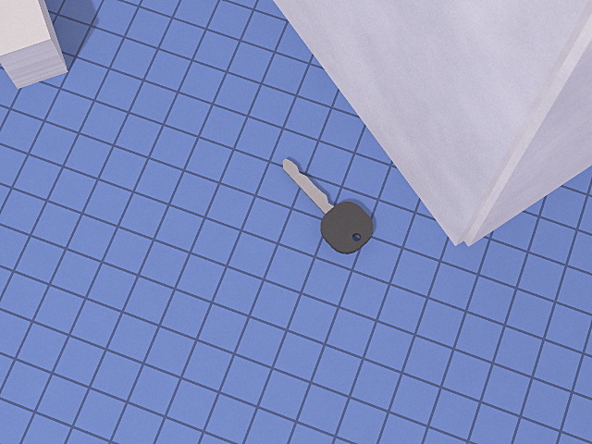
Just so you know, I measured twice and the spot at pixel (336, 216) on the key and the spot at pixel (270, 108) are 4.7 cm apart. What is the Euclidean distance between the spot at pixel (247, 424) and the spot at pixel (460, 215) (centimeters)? 9.5 cm.
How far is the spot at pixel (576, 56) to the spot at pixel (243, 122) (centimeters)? 16.5 cm.
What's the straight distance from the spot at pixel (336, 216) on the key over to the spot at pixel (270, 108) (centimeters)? 4.7 cm.
